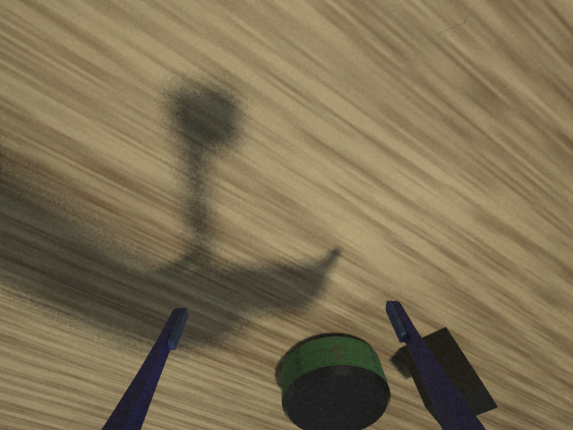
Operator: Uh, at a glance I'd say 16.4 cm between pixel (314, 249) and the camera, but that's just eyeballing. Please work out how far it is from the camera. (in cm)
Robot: It's roughly 20.1 cm from the lens.
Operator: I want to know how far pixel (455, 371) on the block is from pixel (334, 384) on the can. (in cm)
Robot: 8.7 cm or so.
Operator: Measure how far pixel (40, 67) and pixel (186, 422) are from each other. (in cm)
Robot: That's roughly 31.3 cm.
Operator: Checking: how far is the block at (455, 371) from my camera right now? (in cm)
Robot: I'd estimate 21 cm.
